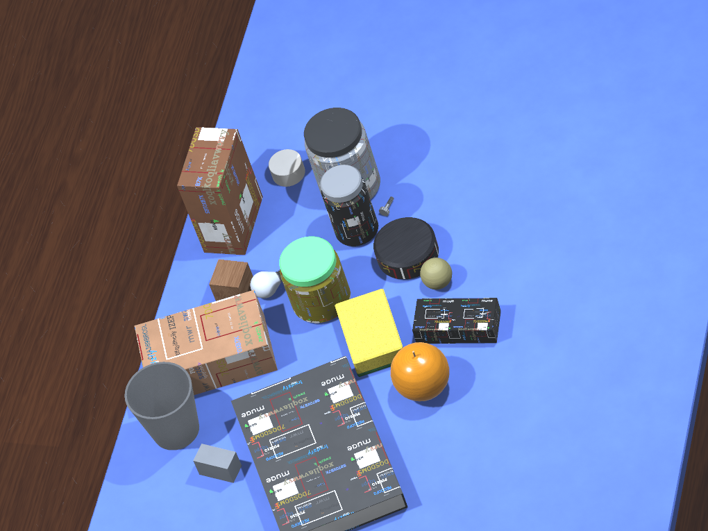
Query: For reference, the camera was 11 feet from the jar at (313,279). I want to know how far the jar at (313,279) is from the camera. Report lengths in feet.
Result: 11 feet
